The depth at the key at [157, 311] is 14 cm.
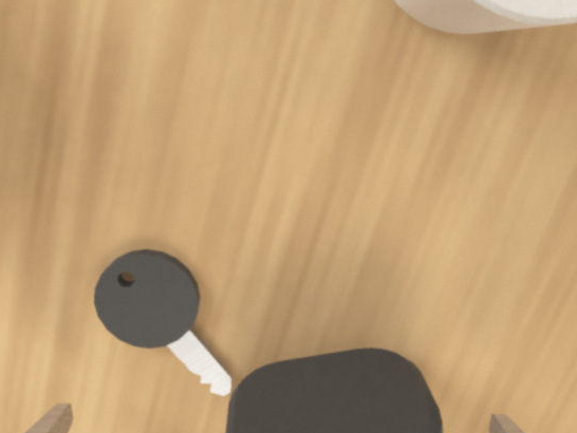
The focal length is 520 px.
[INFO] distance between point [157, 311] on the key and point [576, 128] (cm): 12
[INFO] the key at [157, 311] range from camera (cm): 14
